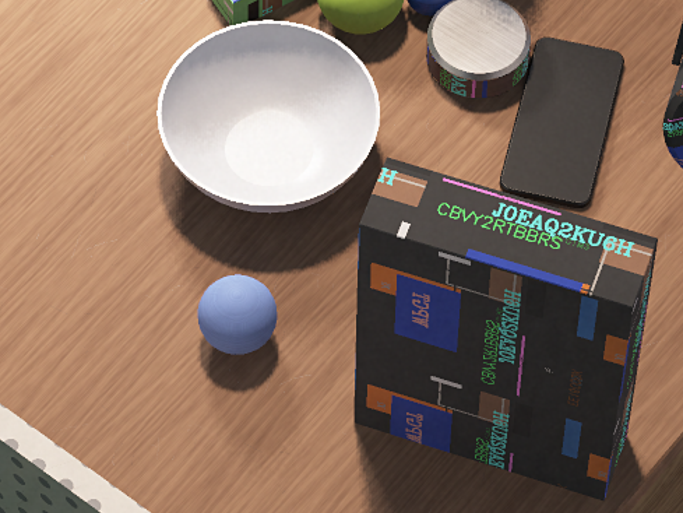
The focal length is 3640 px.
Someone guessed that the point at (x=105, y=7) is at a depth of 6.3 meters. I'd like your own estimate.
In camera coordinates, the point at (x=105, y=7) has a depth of 3.04 meters.
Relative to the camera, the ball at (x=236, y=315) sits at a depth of 2.82 meters.
